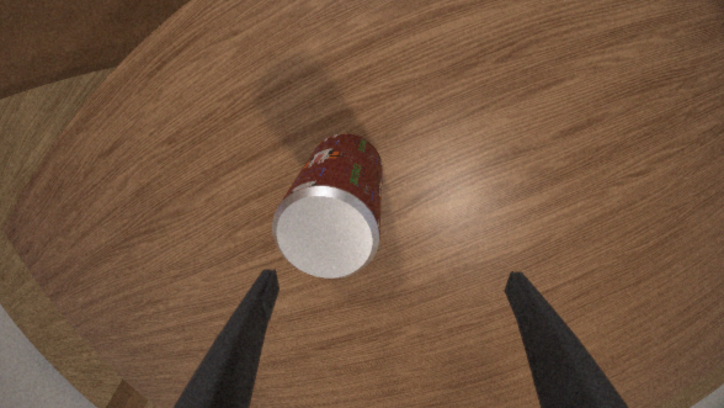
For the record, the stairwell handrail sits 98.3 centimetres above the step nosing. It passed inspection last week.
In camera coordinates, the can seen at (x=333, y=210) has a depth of 18.5 centimetres.
